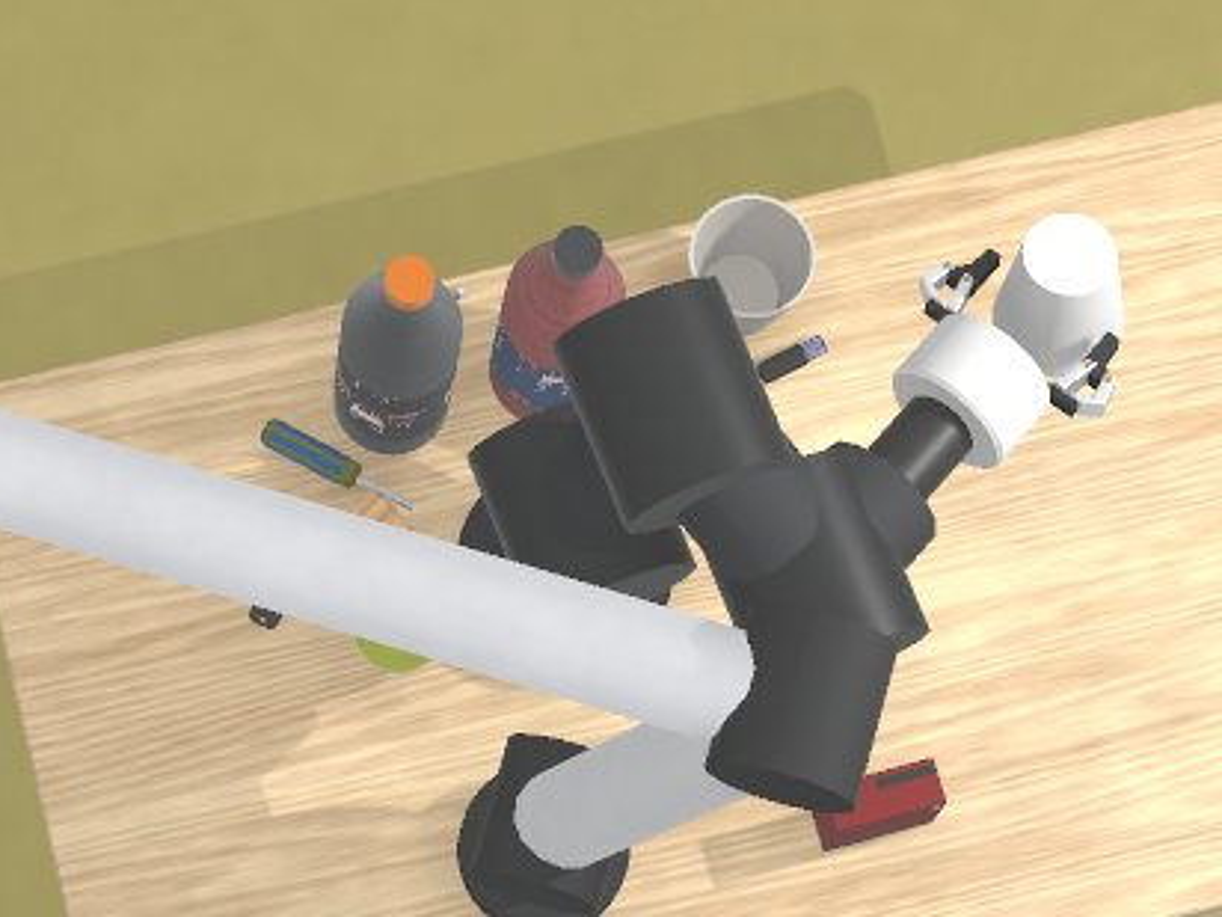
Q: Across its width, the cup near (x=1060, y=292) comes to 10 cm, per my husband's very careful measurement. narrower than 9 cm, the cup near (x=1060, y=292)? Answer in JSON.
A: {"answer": false}
